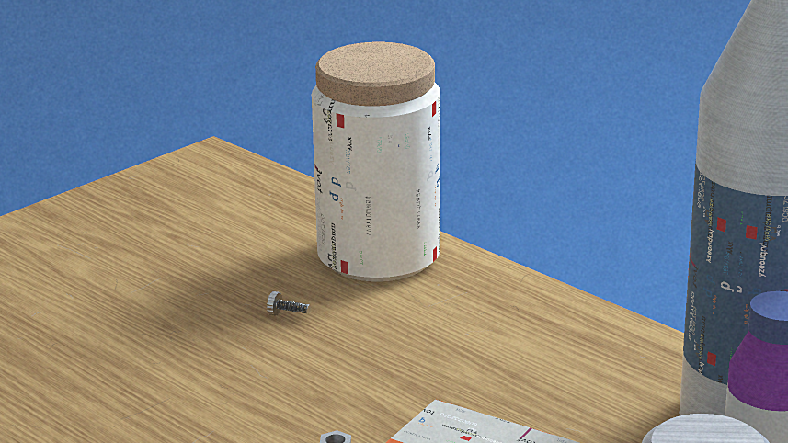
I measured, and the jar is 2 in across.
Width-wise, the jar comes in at 2 in.
